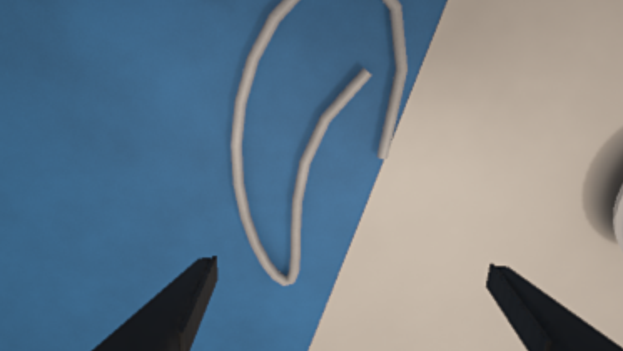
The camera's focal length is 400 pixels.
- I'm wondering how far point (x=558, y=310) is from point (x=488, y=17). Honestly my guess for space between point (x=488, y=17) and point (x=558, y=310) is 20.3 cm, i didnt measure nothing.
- around 14.8 cm
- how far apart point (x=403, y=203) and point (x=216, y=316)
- around 13 cm
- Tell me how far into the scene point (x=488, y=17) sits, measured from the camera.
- around 18.2 cm
